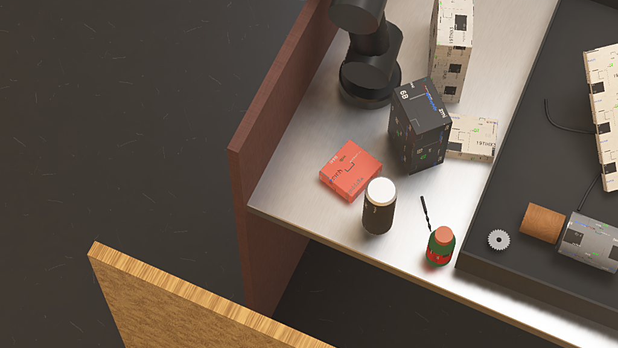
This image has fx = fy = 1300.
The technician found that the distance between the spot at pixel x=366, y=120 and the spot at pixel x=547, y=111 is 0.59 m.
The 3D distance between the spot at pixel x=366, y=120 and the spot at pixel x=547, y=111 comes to 0.59 m.
